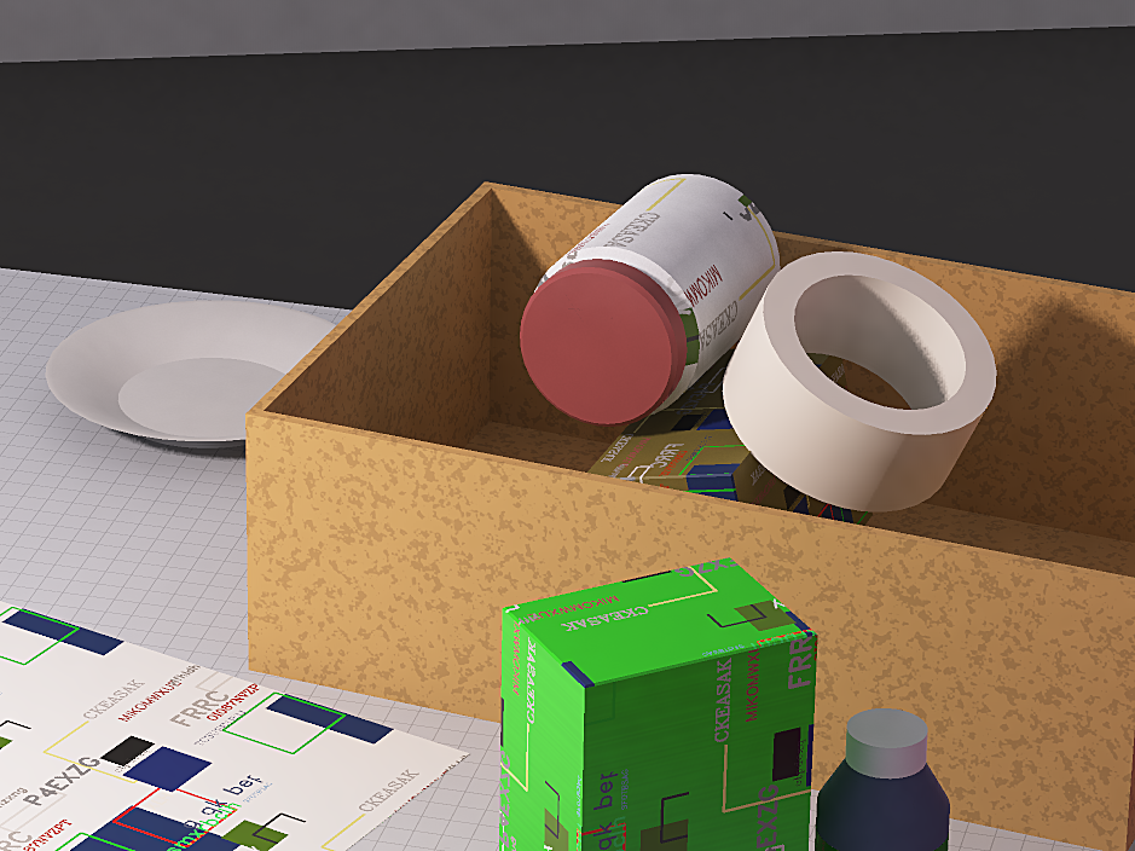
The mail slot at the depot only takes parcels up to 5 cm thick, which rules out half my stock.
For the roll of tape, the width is 10 cm.
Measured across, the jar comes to 8 cm.
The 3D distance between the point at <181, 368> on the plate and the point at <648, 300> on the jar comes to 35 cm.
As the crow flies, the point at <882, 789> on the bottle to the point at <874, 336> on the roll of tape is 33 cm.
